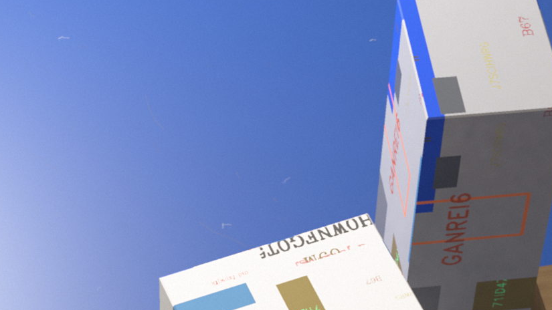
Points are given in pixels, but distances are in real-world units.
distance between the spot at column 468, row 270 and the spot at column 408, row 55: 12 centimetres
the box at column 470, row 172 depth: 99 centimetres
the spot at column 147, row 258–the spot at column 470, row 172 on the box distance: 25 centimetres
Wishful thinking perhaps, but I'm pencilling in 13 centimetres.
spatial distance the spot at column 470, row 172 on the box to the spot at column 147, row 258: 25 centimetres
